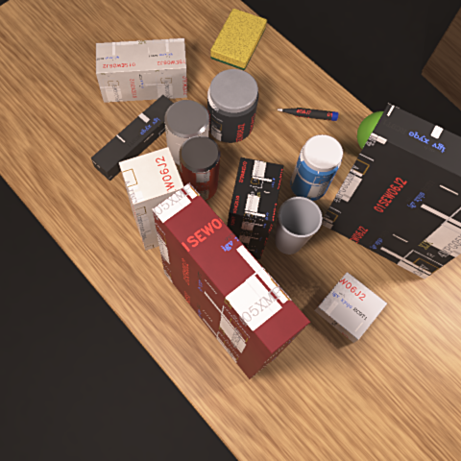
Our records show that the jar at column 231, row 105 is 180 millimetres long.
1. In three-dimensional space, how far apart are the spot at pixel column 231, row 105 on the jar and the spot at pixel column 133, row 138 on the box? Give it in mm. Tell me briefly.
I get 263 millimetres.
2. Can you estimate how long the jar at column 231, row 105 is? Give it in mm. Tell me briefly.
No need to estimate: it's 180 millimetres.
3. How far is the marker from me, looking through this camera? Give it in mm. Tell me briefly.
That's 1410 millimetres.
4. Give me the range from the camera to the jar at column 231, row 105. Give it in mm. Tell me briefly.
Depth: 1267 millimetres.
